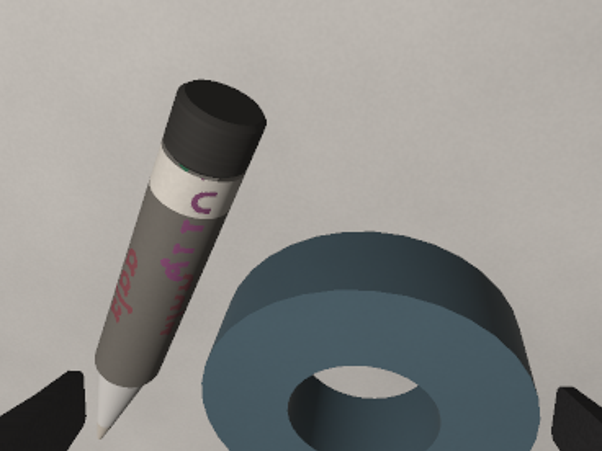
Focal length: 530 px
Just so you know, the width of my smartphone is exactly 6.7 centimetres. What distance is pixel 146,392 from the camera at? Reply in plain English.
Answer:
Measured from the camera, pixel 146,392 is 14.8 centimetres away.
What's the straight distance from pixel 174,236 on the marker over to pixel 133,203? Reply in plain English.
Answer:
Straight-line distance, pixel 174,236 on the marker to pixel 133,203: 2.2 centimetres.
